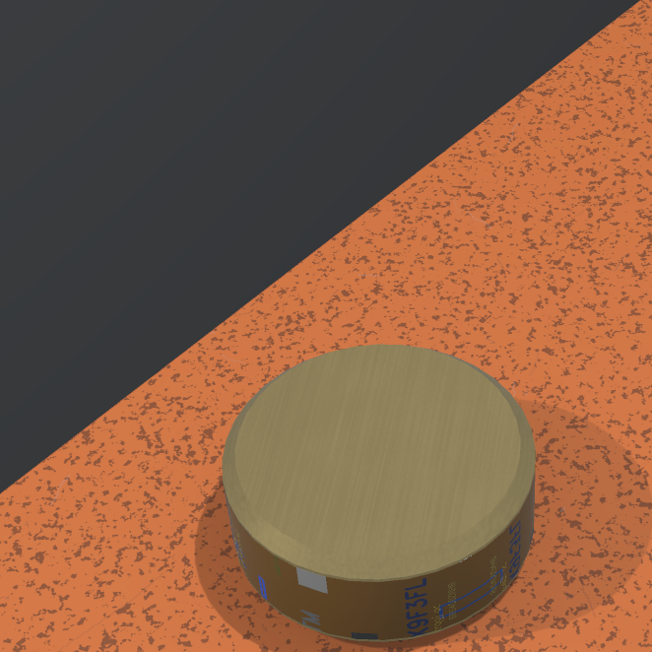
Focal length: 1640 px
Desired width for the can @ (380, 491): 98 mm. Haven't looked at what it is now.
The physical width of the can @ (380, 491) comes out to 82 mm.
